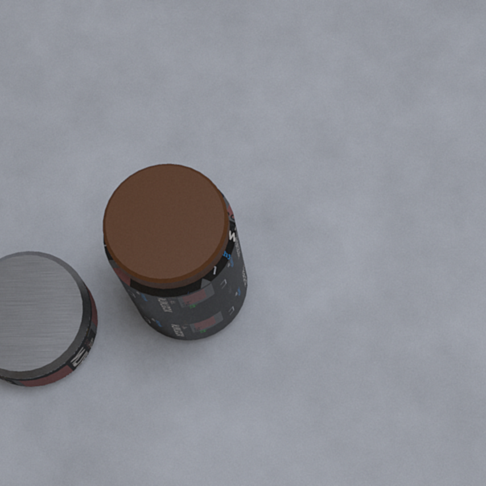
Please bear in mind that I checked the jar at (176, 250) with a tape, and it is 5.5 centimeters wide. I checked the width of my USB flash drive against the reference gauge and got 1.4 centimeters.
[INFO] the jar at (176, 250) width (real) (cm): 5.5
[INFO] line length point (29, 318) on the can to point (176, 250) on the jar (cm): 10.8
